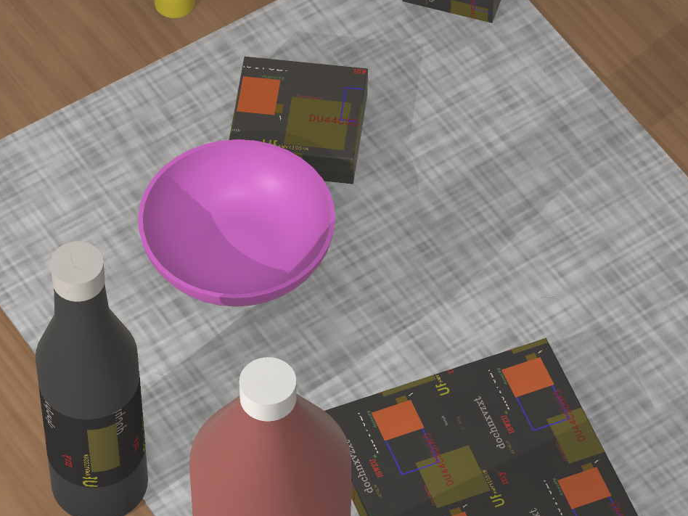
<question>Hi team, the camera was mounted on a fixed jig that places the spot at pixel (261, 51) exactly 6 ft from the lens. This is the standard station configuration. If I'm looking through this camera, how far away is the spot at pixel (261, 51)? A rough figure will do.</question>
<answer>6 ft</answer>
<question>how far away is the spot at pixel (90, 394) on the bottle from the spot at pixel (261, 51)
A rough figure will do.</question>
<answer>1 ft</answer>
